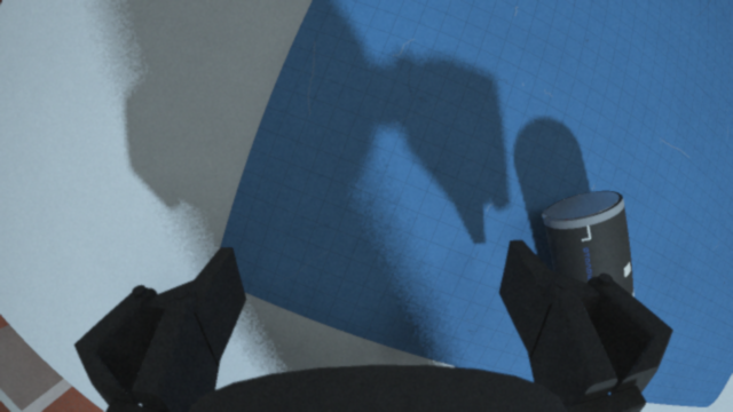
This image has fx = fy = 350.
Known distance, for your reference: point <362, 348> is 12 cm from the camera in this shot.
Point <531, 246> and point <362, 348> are 7.1 cm apart.
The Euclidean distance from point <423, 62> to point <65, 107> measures 15.3 cm.
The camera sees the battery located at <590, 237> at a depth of 8.5 cm.
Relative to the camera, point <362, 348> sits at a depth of 12 cm.
